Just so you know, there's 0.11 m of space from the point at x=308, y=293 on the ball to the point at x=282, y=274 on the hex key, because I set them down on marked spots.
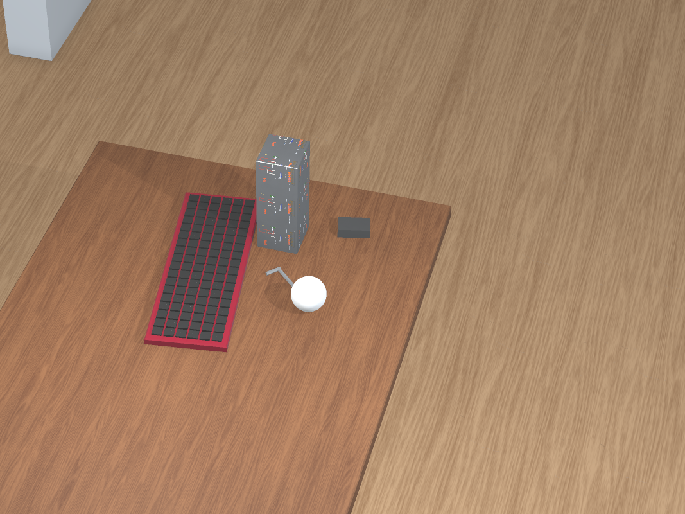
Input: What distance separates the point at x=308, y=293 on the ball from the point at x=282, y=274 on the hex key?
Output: 0.11 m
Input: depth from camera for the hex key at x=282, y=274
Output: 2.92 m
